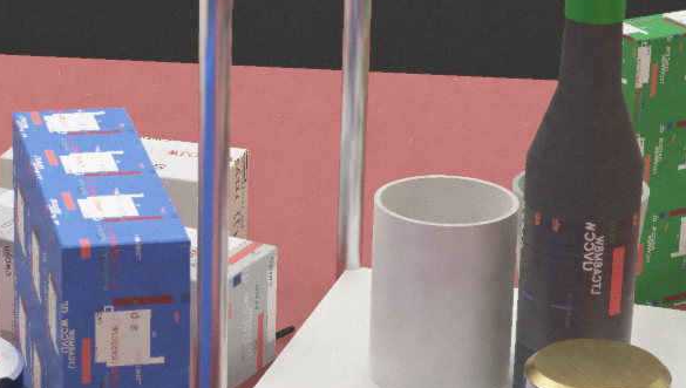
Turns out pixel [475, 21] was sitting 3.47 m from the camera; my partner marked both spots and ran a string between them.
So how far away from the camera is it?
3.47 m

